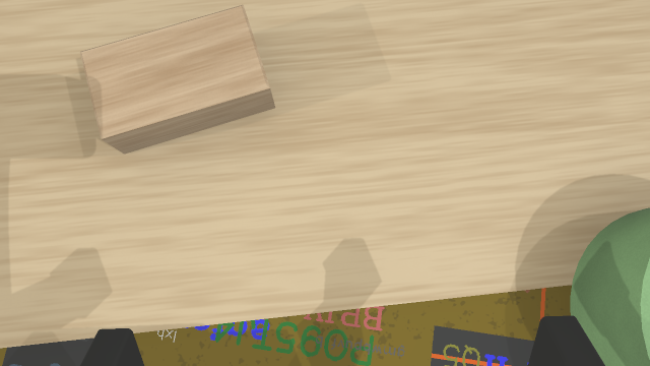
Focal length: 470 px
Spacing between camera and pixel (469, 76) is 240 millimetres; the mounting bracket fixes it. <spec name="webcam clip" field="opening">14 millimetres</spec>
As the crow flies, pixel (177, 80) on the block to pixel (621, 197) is 215 millimetres.
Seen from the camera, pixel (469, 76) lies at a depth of 240 millimetres.
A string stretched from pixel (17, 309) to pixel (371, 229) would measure 166 millimetres.
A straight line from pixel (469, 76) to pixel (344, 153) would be 75 millimetres long.
